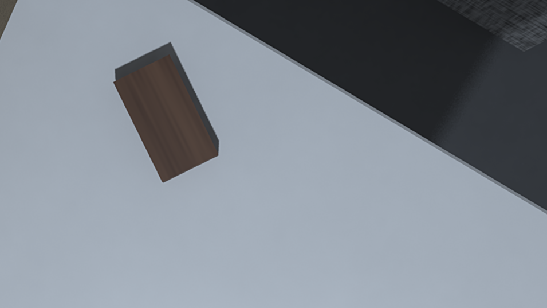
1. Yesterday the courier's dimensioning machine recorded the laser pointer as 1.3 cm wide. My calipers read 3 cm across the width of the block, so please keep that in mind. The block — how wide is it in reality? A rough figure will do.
3 cm
